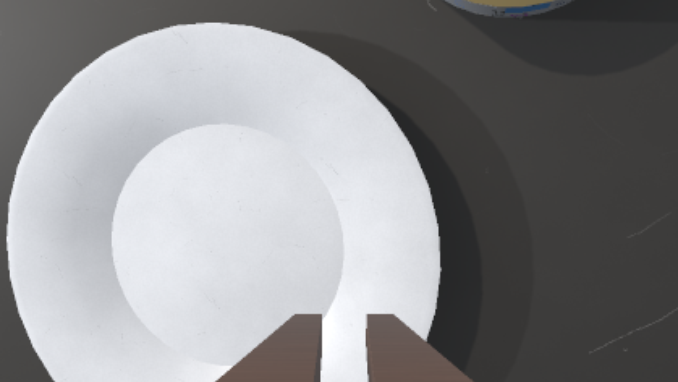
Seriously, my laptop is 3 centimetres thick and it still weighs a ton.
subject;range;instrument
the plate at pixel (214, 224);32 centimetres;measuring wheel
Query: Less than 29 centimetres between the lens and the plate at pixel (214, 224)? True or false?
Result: False
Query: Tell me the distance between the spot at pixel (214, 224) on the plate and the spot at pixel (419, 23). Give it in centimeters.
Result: 12 centimetres
